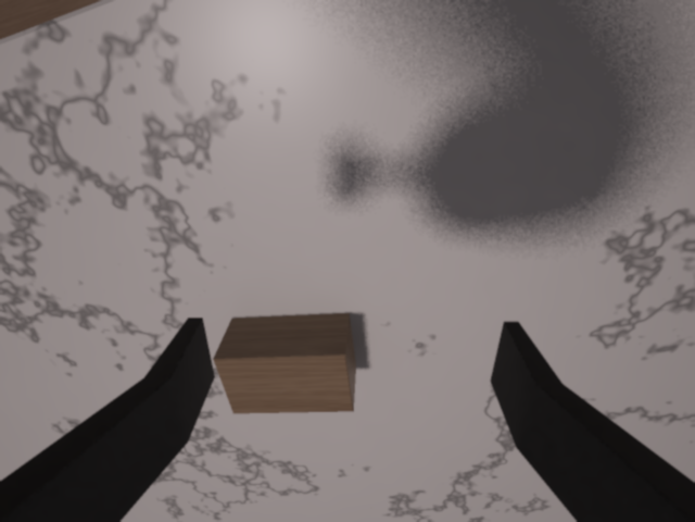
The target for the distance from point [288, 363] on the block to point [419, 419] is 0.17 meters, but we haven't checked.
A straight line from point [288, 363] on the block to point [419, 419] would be 0.13 meters long.
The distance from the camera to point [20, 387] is 0.32 meters.
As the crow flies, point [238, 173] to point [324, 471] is 0.26 meters.
